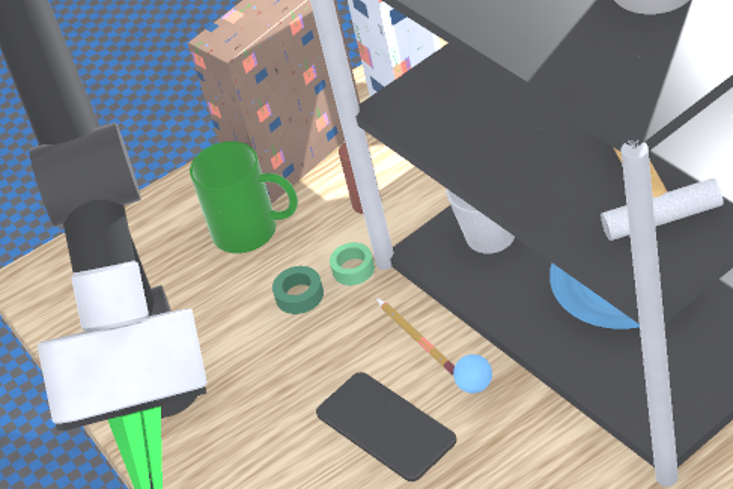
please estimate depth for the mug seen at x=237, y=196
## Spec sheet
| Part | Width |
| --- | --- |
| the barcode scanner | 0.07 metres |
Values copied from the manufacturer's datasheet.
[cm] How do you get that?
Actual span: about 12.2 cm
Edges: (194, 159), (273, 233)
Span in the image = sqrt((273 - 194)^2 + (233 - 159)^2) = 108 px
Focal length: about 1850 px
Depth = focal length * actual span / span in the image = 1850 * 12.2 / 108 = 209.0 cm
